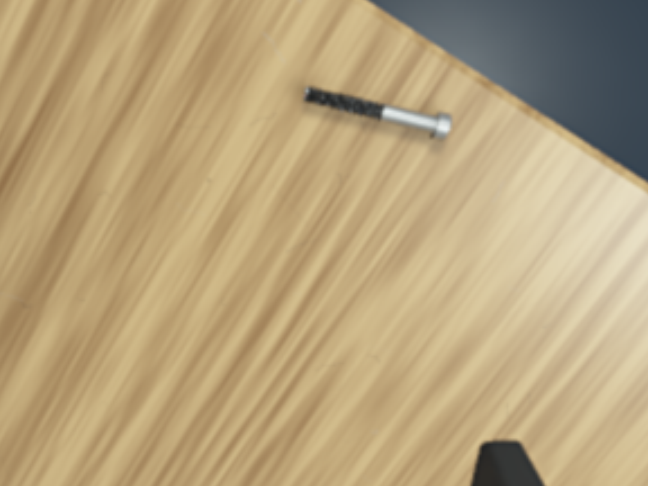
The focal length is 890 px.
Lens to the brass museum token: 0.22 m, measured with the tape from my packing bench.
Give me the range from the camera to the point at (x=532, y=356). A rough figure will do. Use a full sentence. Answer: The point at (x=532, y=356) sits 0.22 m from the camera.
